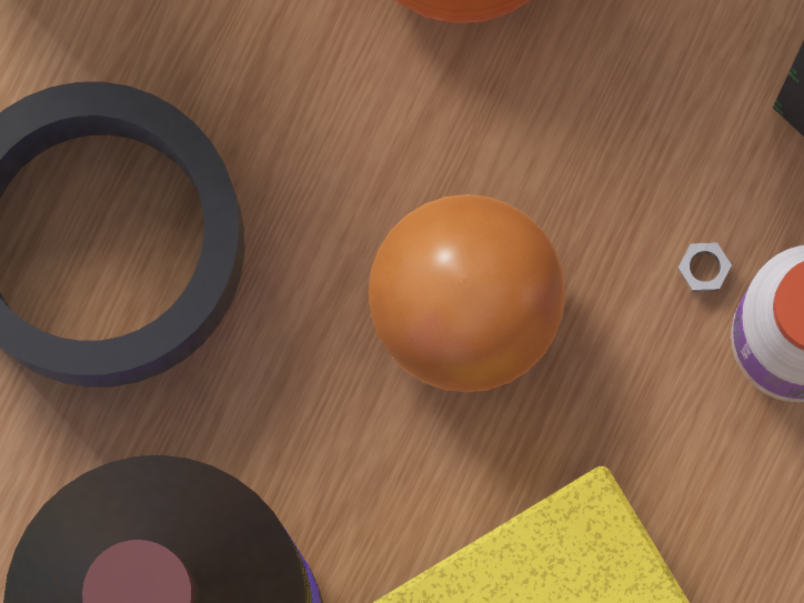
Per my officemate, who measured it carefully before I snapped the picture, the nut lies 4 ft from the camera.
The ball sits 4 ft from the camera.
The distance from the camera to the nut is 4 ft.
